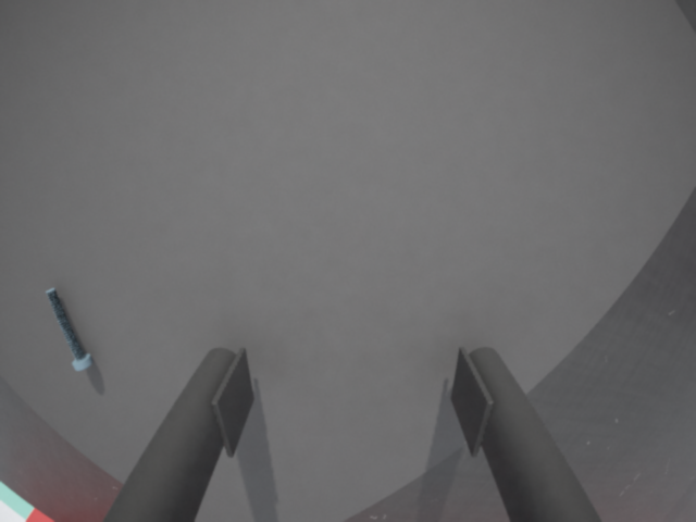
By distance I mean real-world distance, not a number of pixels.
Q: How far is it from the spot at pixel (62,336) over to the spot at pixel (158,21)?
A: Approximately 133 millimetres.
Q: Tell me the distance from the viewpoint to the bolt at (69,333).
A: 107 millimetres or so.
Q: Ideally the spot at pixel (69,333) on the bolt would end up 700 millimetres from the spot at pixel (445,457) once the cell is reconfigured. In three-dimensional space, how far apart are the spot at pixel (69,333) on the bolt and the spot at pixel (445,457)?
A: About 167 millimetres.
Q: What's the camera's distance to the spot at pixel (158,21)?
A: 80 millimetres.
